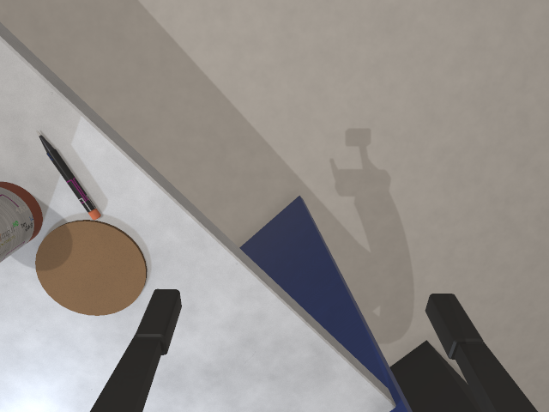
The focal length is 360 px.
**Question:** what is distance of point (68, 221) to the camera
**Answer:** approx. 34.3 cm

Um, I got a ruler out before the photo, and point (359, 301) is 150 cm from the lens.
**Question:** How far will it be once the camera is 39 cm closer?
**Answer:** 111 cm

